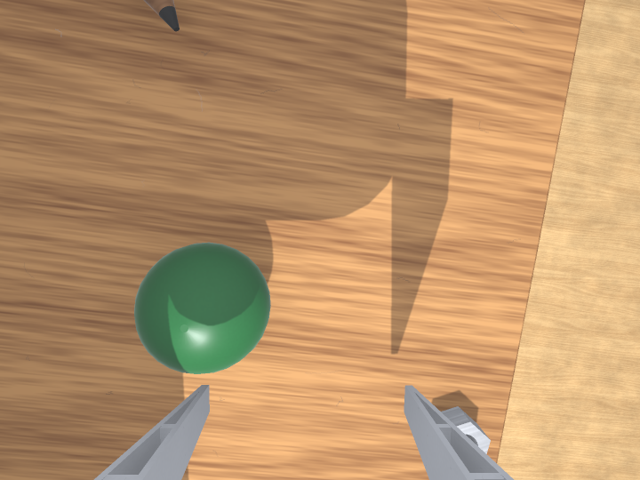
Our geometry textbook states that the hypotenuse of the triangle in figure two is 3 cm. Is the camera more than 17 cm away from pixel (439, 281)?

No.

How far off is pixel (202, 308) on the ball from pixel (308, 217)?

5 cm.

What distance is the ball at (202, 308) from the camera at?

9 cm.

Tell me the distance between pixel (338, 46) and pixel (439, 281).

9 cm.

